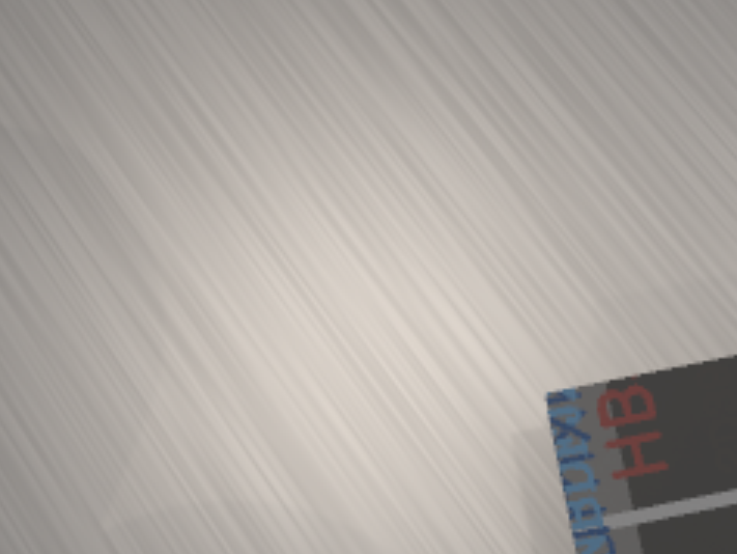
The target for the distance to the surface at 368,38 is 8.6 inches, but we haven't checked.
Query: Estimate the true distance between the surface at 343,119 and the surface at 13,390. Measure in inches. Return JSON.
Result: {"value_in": 3.3}
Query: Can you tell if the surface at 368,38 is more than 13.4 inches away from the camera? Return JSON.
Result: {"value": false}
